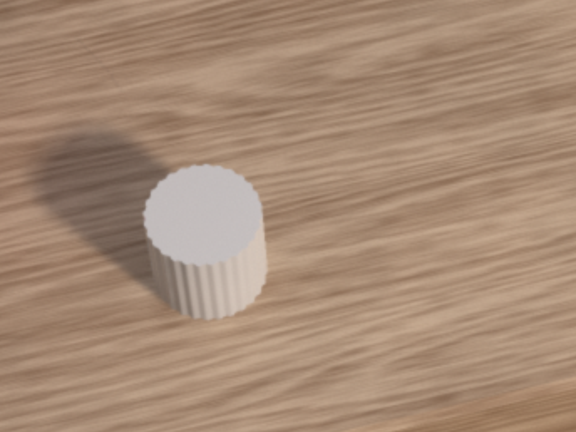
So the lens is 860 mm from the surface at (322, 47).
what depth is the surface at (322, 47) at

860 mm.

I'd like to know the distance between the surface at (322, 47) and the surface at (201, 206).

101 mm.

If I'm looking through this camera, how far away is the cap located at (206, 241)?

779 mm.

